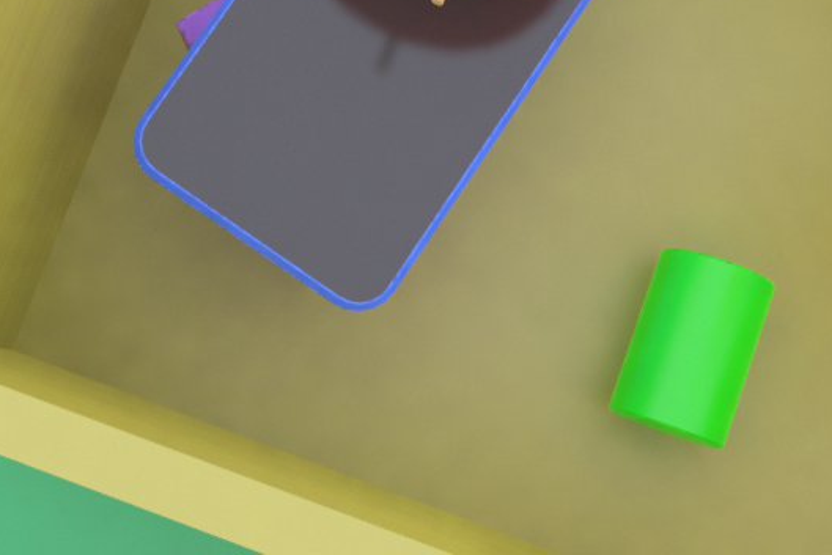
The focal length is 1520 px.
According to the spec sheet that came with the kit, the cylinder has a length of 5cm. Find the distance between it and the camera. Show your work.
Real span ≈ 5.0 cm, as given
Edge pixels: (664, 431), (721, 259)
Apparent span = √((721 − 664)² + (431 − 259)²) = 181 px
Distance from the camera = focal length × real span / apparent span = 1520 × 5.0 / 181 = 42.0 cm
